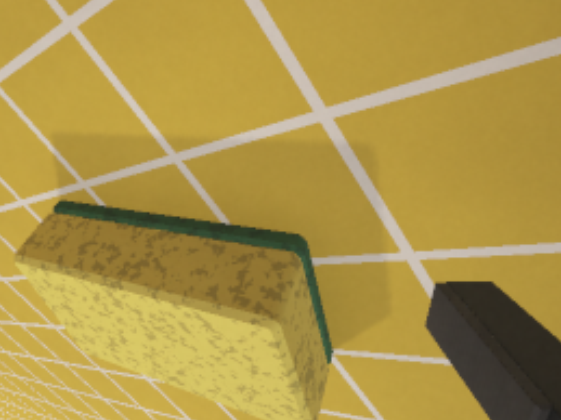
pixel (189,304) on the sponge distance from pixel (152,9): 81 millimetres.
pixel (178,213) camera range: 157 millimetres.
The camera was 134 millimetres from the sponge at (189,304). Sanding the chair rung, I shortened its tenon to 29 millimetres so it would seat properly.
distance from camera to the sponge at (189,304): 134 millimetres.
